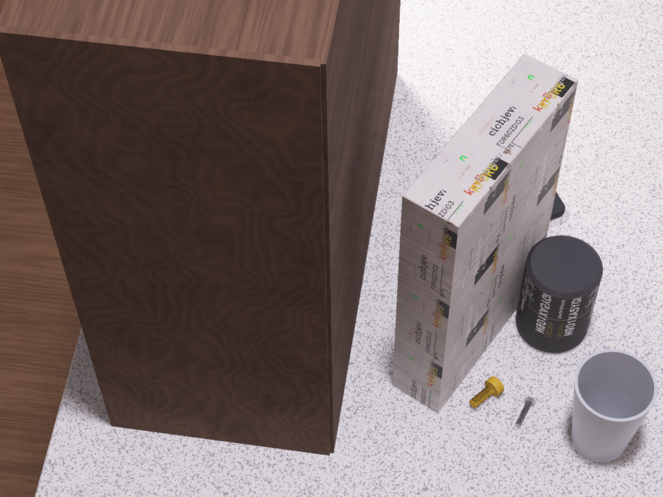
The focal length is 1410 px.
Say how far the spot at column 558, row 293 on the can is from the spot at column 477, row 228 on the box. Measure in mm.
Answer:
195 mm
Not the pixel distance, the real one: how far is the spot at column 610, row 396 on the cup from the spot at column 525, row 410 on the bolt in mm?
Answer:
84 mm
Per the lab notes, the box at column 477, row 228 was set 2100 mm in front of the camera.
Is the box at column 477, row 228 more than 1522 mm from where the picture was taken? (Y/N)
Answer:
Y
